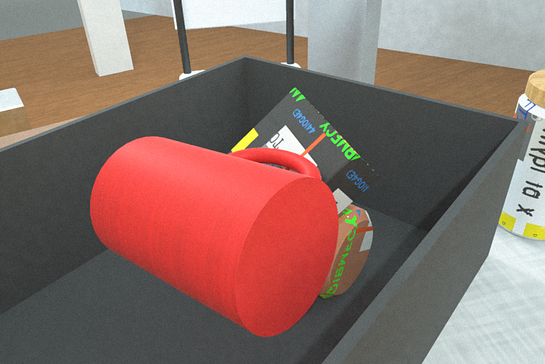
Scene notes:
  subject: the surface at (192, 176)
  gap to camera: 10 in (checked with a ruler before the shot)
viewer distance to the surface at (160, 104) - 18 in.
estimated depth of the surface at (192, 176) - 10 in.
